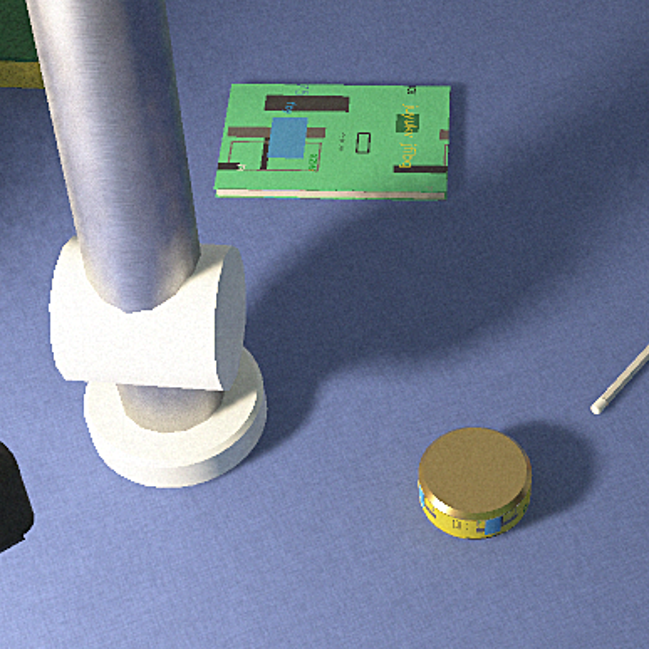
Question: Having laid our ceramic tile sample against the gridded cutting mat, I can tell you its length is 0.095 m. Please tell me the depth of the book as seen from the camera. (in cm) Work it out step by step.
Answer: True size ≈ 20.7 cm
Edges: (222, 140), (447, 143)
Size in the image = sqrt((447 - 222)^2 + (143 - 140)^2) = 225 px
Focal length ≈ 1400 px
Distance = focal length * true size / size in the image = 1400 * 20.7 / 225 = 128.8 cm
